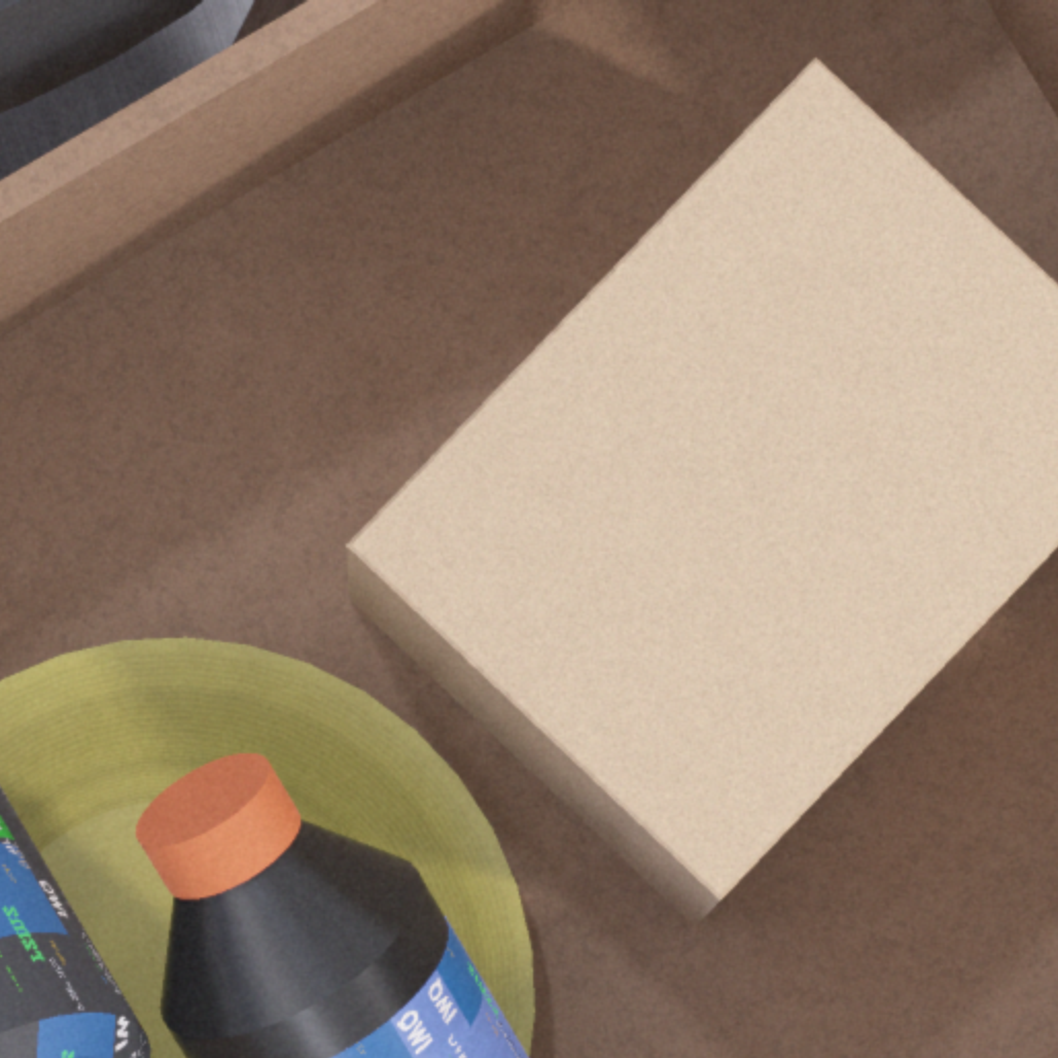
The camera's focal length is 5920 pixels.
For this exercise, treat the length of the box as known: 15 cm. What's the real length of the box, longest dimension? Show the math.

Physical size = 15.0 cm, as given
There's nothing to calculate: the length is 15.0 cm.
